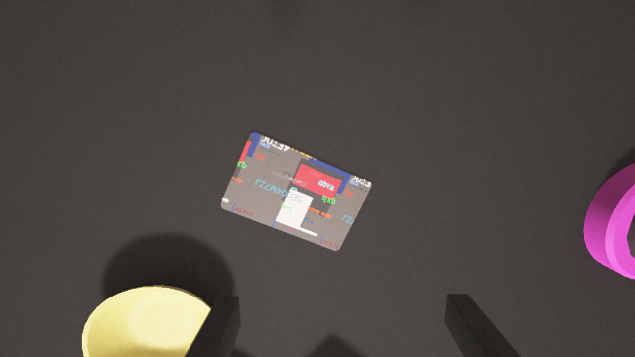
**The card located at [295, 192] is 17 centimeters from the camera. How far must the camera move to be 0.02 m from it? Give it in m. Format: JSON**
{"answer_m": 0.15}

